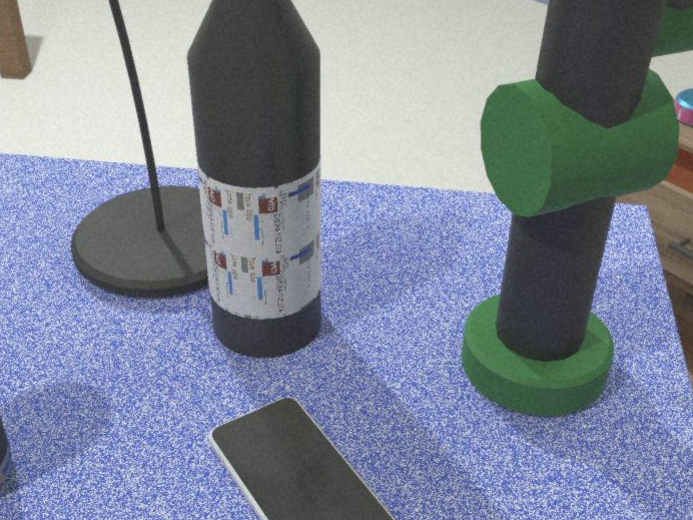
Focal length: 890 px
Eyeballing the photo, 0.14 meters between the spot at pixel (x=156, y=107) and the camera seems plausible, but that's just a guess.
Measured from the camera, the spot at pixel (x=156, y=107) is 3.078 meters away.
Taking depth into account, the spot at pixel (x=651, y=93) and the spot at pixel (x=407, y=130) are 2.445 meters apart.
